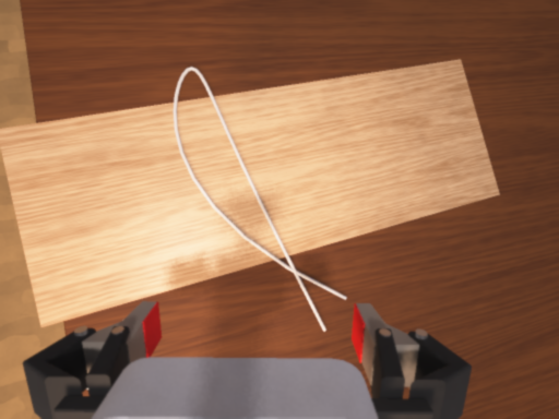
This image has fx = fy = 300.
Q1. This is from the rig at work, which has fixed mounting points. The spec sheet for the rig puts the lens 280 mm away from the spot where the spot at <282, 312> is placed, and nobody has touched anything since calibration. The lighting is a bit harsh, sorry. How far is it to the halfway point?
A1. 140 mm.

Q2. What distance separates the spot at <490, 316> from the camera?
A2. Around 328 mm.

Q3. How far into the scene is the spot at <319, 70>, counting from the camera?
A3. Around 312 mm.

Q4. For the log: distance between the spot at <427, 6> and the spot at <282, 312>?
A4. Around 385 mm.

